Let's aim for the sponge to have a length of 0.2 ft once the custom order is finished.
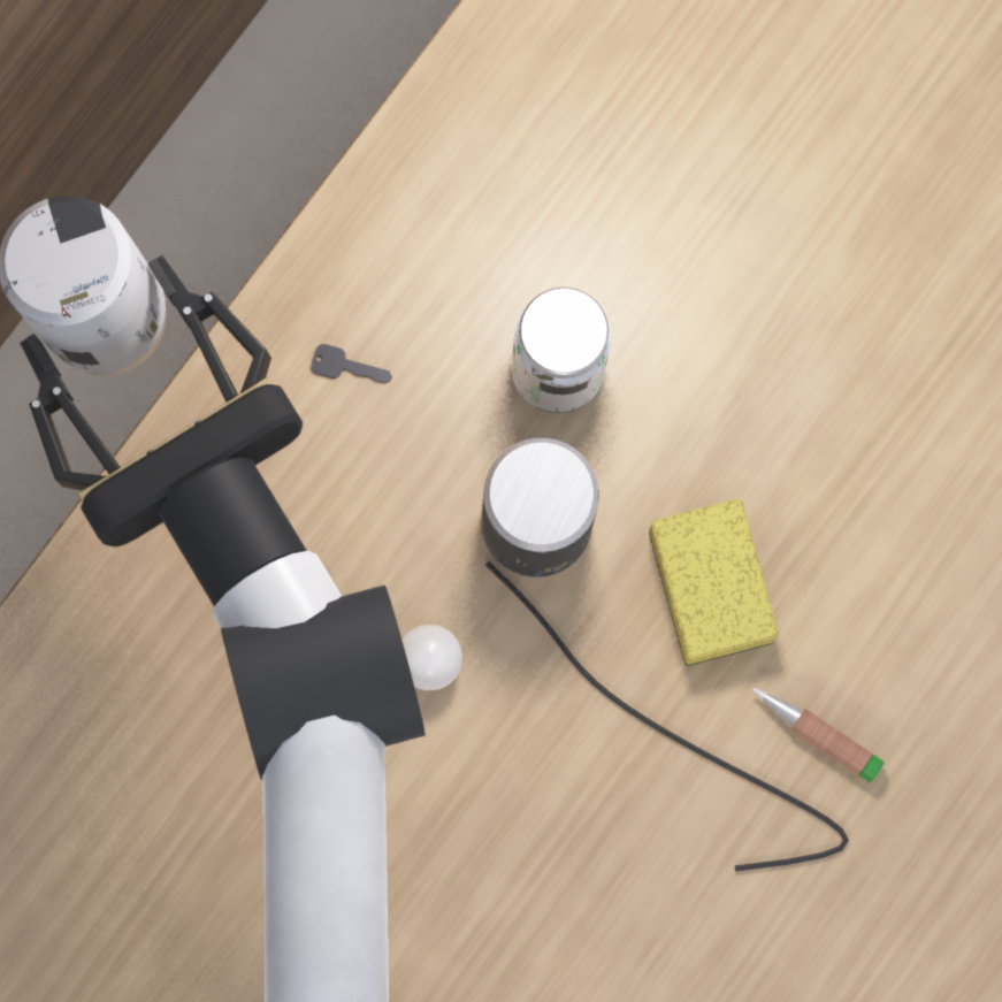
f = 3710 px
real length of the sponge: 0.3 ft.
